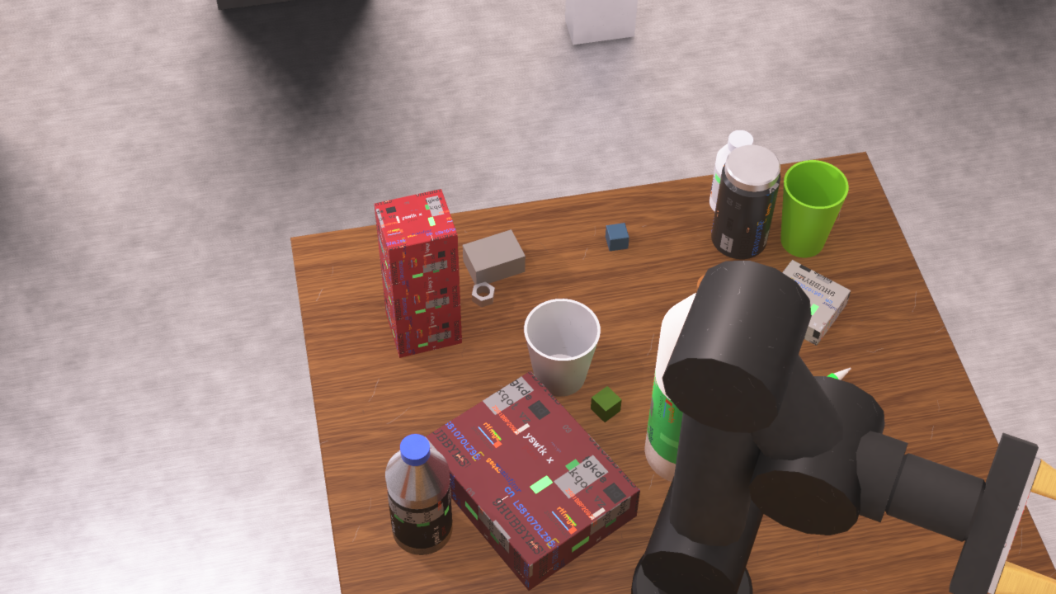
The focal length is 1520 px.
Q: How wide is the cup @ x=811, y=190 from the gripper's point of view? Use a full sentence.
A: Width-wise, the cup @ x=811, y=190 comes in at 0.07 m.
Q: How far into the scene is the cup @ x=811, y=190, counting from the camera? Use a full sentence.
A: The camera depth at the cup @ x=811, y=190 is 1.89 m.
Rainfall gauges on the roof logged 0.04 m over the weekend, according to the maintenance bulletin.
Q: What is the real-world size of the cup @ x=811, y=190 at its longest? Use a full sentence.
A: The true length of the cup @ x=811, y=190, not its pixel size, is 0.12 m.
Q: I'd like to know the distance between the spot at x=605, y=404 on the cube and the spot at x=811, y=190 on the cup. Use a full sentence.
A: Taking depth into account, the spot at x=605, y=404 on the cube and the spot at x=811, y=190 on the cup are 0.4 m apart.
